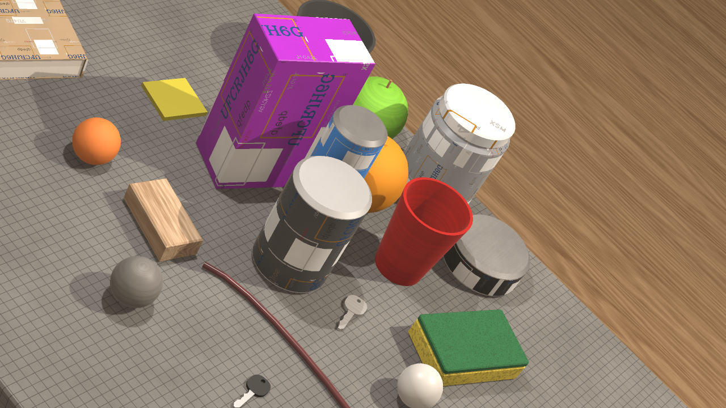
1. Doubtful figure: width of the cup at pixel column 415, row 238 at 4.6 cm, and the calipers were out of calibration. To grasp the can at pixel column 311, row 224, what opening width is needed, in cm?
7.2 cm
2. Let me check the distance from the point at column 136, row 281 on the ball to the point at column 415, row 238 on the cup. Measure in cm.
26.6 cm
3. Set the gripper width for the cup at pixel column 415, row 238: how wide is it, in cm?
6.2 cm
